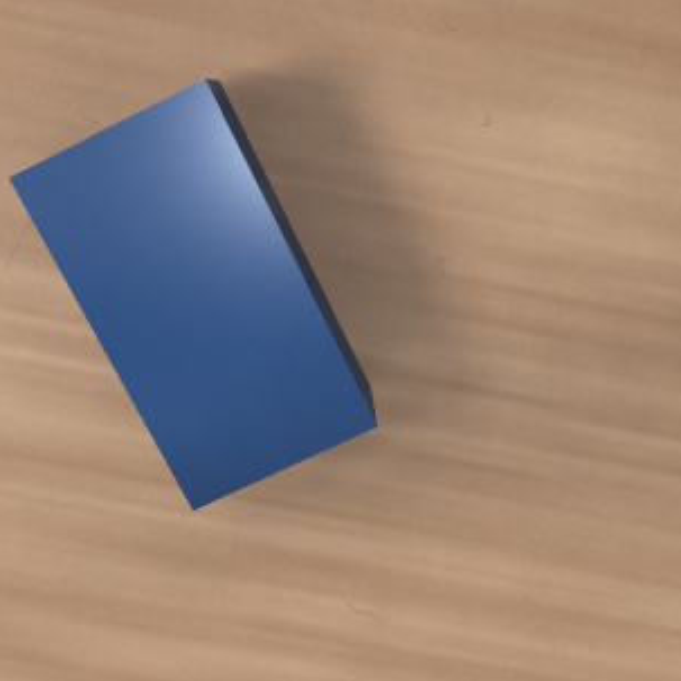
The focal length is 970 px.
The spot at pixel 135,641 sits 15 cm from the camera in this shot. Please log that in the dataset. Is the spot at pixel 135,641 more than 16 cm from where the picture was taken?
no
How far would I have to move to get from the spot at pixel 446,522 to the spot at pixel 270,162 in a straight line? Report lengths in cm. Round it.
6
